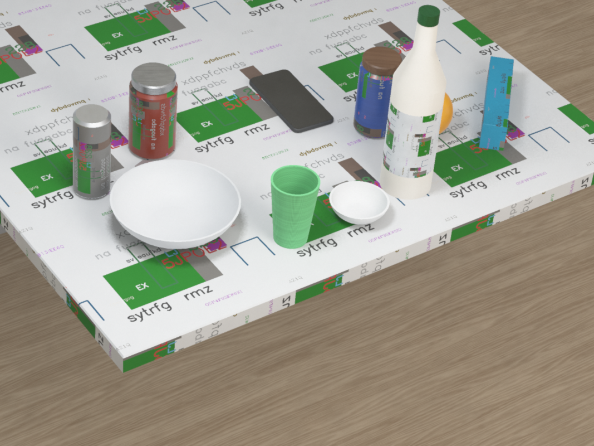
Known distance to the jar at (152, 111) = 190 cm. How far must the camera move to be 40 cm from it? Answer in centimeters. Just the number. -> 150
